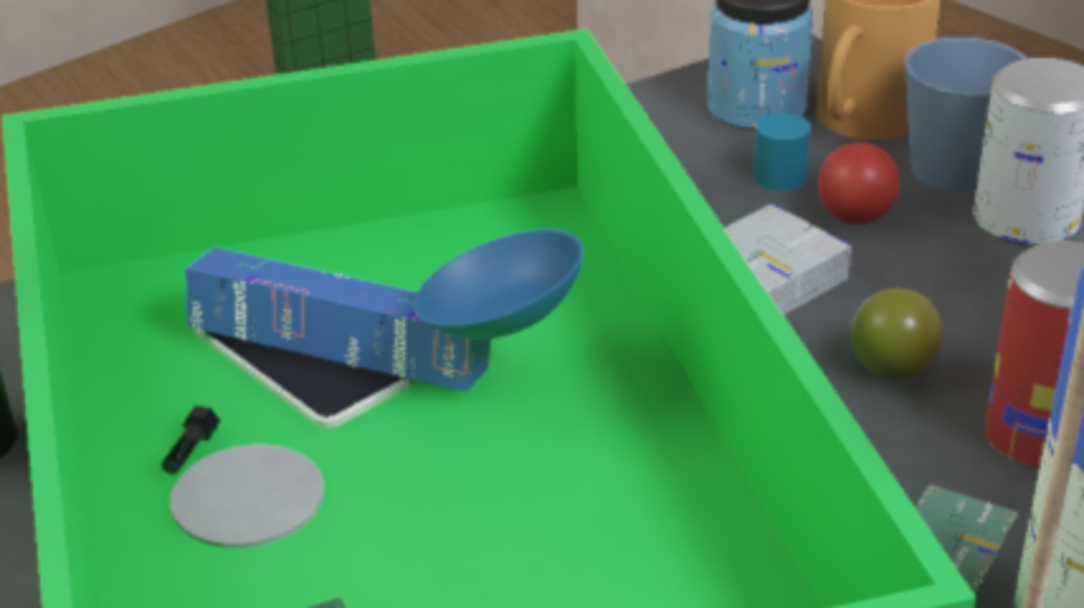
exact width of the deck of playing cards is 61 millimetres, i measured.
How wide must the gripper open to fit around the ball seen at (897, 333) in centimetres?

Just about 5.4 centimetres.

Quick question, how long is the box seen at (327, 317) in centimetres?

That's around 20.2 centimetres.

